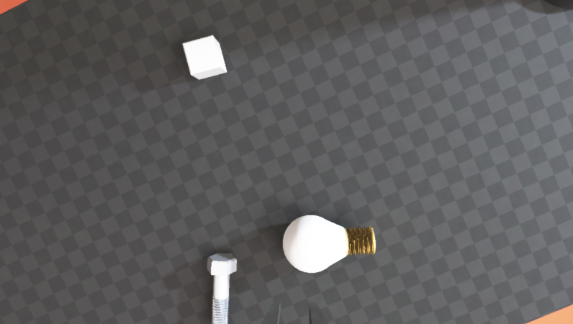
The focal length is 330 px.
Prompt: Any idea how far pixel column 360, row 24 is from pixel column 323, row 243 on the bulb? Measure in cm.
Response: approx 20.7 centimeters

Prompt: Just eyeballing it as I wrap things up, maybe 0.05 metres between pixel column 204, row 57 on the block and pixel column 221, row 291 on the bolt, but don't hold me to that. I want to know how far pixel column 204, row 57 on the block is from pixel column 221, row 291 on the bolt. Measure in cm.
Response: 21.9 centimeters

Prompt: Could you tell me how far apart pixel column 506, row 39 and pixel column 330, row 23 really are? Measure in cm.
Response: Looks like 16.7 centimeters.

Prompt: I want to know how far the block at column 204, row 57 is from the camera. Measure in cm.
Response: Depth: 29.2 centimeters.

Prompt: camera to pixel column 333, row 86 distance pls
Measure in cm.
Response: 31.8 centimeters or so.

